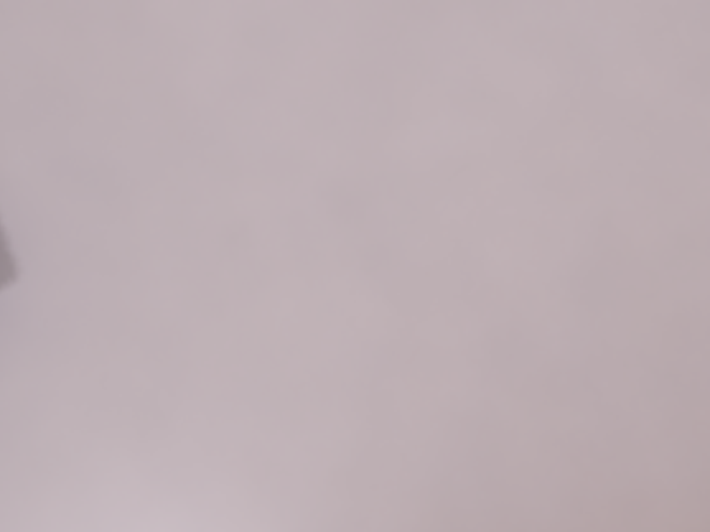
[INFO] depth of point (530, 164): 0.201 metres
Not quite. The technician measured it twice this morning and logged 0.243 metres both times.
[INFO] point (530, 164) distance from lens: 0.243 metres
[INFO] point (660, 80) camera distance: 0.239 metres
